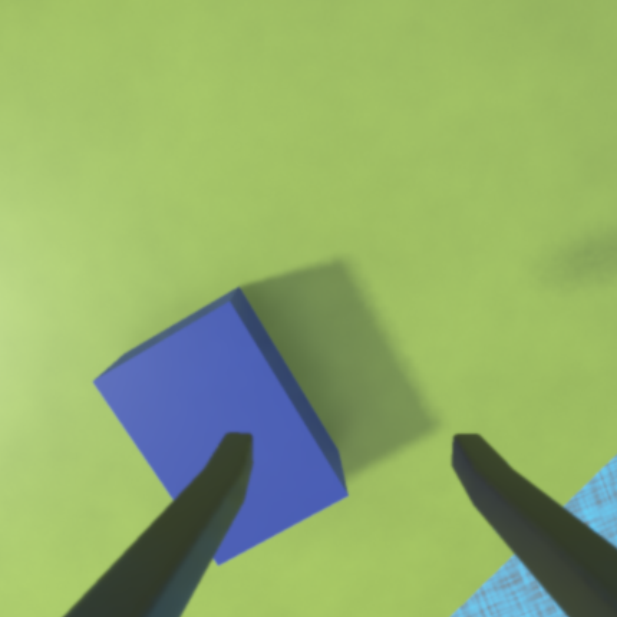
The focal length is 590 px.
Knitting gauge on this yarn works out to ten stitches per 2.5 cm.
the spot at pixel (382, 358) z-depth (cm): 26.2
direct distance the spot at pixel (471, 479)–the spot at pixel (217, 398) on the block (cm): 11.4
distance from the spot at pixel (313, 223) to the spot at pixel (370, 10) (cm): 8.5
